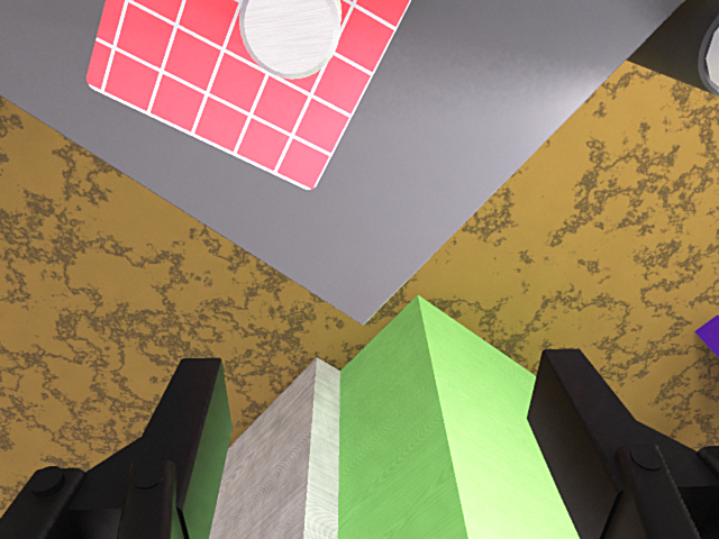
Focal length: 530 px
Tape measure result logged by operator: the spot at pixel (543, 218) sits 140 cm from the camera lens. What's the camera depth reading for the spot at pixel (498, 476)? 108.9 cm.
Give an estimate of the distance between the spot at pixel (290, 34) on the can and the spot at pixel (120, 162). 24.8 cm.
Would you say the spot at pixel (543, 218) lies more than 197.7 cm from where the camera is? No.
